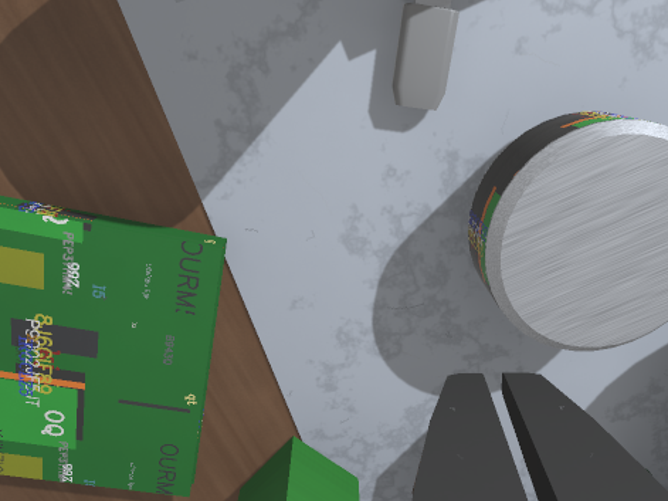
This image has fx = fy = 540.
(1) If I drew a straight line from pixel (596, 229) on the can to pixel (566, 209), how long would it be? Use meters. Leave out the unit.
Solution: 0.013
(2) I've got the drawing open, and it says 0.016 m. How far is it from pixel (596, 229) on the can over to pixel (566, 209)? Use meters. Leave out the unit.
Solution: 0.016
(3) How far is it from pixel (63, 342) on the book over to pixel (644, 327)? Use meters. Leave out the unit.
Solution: 0.267
